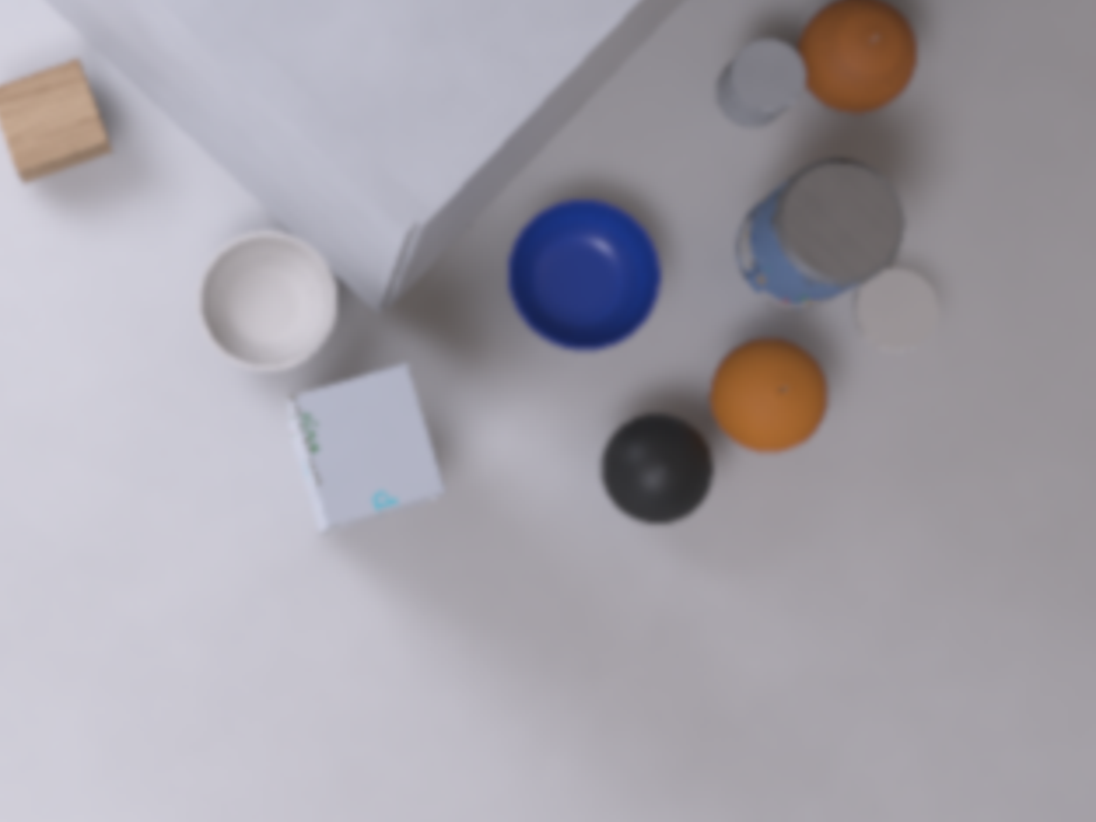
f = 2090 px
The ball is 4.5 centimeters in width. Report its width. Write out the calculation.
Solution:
Real size = 4.5 cm (your figure)
There's nothing to calculate: the width is 4.5 cm.
